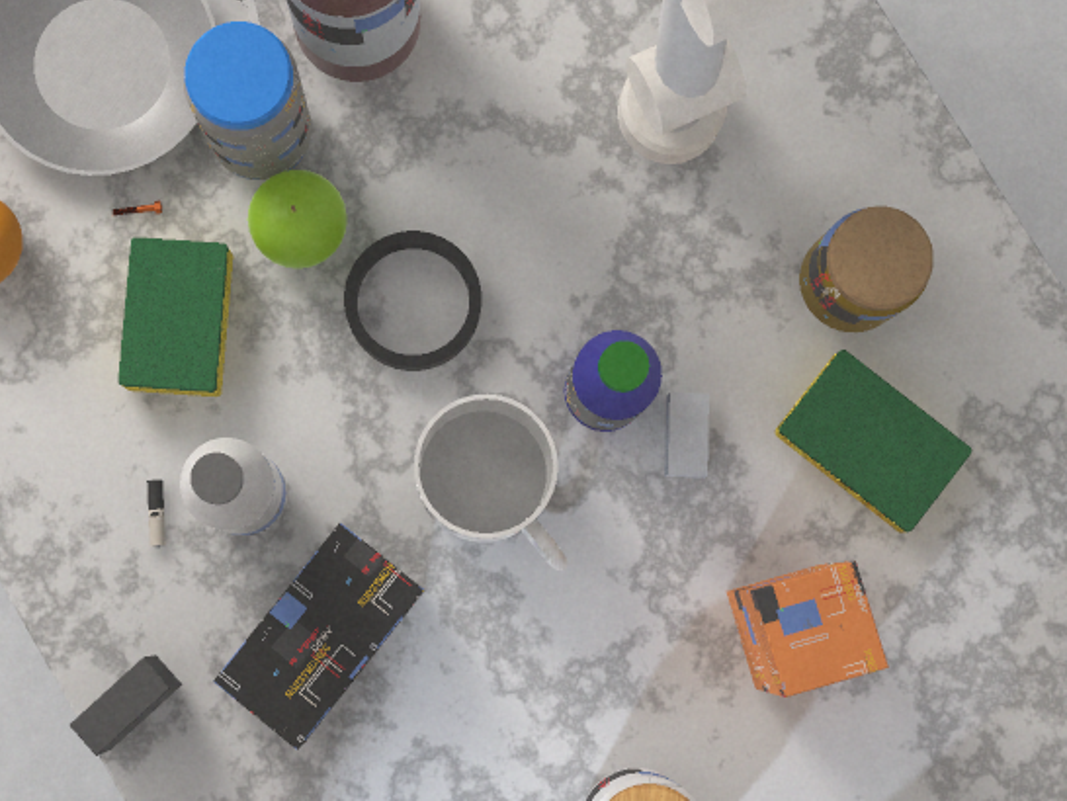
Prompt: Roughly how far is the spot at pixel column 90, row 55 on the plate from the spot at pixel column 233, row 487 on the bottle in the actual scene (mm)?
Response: 373

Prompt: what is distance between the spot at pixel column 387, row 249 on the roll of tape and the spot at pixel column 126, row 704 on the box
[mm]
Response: 343

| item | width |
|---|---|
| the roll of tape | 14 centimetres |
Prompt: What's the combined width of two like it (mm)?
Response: 280

